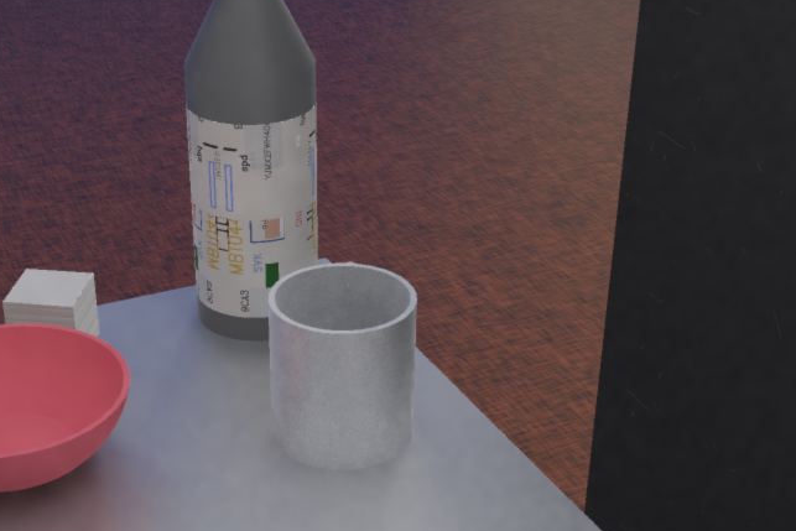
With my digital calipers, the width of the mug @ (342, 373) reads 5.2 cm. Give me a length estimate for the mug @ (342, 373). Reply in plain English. The true length of the mug @ (342, 373), not its pixel size, is 7.8 cm.
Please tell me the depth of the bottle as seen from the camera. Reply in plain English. Seen from the camera, the bottle lies at a depth of 56.5 cm.
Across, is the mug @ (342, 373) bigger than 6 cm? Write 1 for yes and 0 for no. 0
